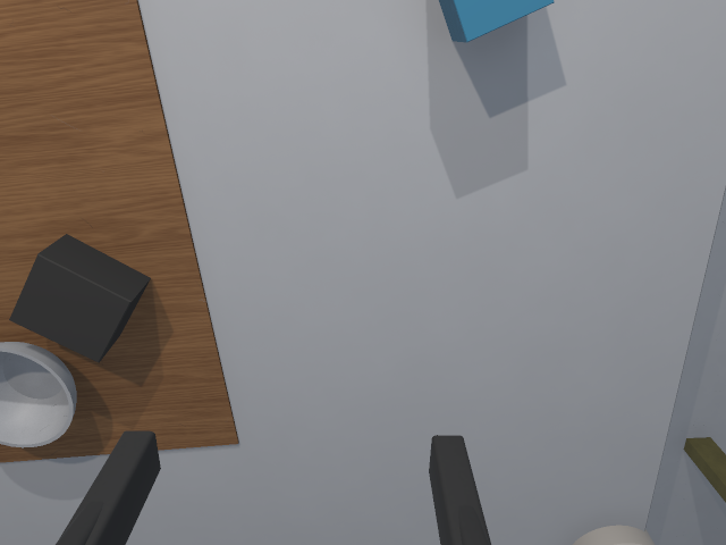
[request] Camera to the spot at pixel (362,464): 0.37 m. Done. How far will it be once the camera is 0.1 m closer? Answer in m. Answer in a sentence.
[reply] That would be 0.27 m.
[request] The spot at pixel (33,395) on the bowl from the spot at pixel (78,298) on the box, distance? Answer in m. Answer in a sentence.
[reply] Taking depth into account, the spot at pixel (33,395) on the bowl and the spot at pixel (78,298) on the box are 0.104 m apart.
